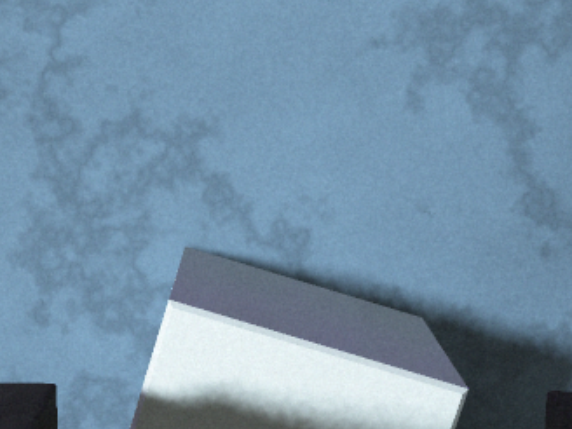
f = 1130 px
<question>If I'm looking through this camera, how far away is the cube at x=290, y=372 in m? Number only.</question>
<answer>0.161</answer>
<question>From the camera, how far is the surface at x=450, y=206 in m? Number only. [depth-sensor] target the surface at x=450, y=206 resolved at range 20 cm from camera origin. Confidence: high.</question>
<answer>0.2</answer>
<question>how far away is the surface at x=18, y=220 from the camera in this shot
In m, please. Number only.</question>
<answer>0.198</answer>
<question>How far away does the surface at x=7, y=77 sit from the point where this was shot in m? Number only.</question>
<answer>0.194</answer>
